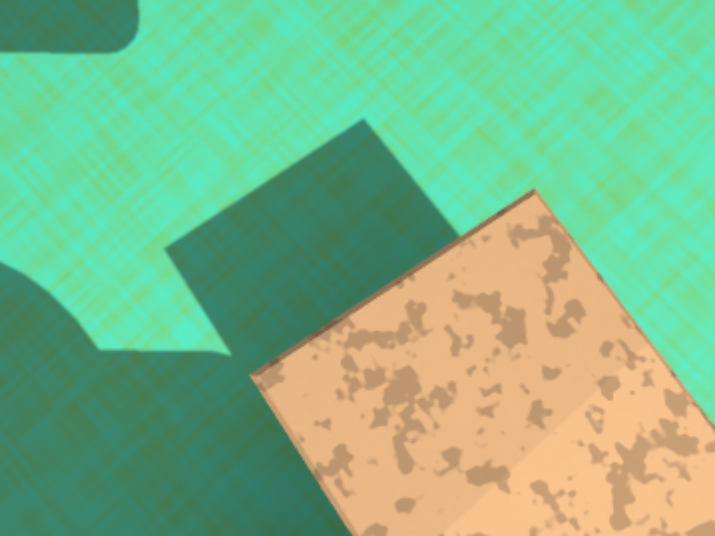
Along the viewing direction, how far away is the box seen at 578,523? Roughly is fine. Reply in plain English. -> I'd estimate 10cm.
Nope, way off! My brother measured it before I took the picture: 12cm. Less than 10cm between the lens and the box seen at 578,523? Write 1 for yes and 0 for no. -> 0
